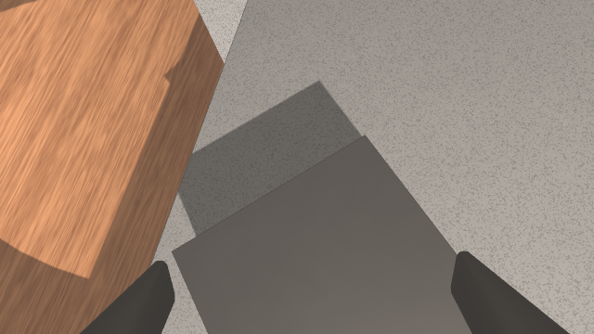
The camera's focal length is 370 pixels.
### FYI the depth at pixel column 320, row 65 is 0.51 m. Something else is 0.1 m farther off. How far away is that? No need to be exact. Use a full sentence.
It works out to 0.61 m.

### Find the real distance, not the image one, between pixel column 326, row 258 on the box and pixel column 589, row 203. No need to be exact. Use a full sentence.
Taking depth into account, pixel column 326, row 258 on the box and pixel column 589, row 203 are 0.31 m apart.

